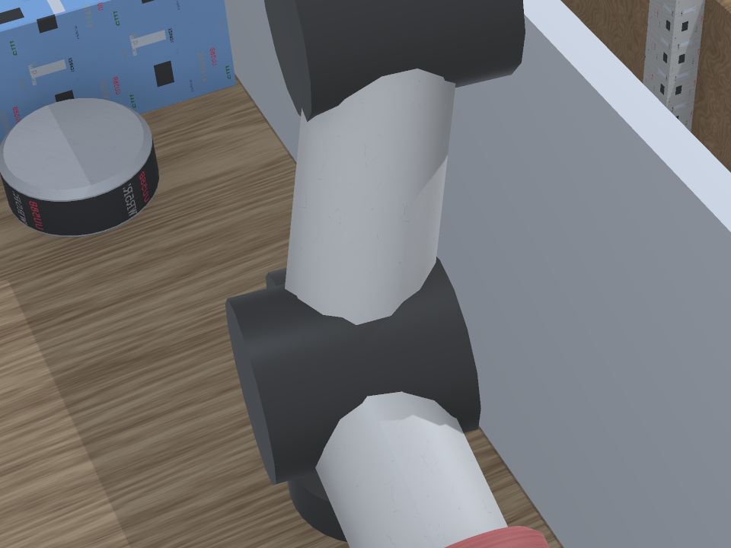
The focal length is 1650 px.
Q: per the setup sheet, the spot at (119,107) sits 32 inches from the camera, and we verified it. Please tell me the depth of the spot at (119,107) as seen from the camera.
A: 32 inches, as you mentioned.
